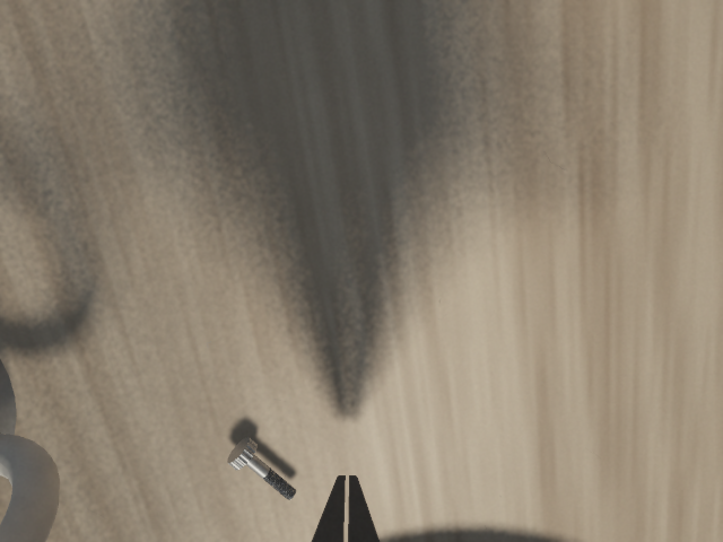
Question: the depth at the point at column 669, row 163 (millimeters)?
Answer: roughly 147 millimetres

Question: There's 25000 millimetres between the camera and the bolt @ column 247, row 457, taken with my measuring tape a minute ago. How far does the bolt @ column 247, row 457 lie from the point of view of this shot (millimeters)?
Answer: That 25000 millimetres doesn't fit this picture. I'd estimate 167 millimetres.

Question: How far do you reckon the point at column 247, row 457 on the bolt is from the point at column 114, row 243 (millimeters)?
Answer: roughly 72 millimetres

